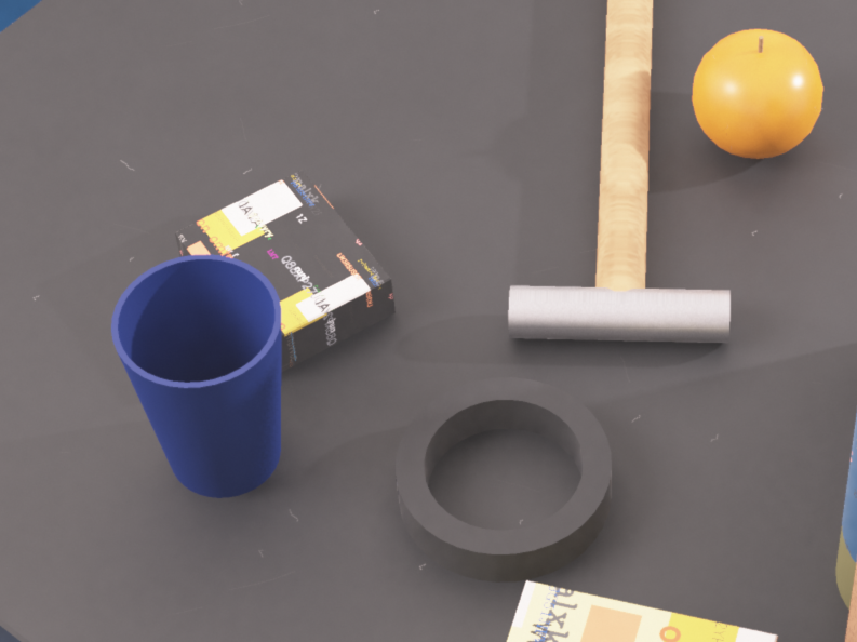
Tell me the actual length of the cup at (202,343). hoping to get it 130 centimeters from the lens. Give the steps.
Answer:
Depth ~ 116.9 cm
Opposite edges: (196, 255), (196, 493)
Apparent size = 493 - 255 = 238 px
Focal length ~ 2460 px
True size = depth * apparent size / focal length = 116.9 * 238 / 2460 = 11.3 cm
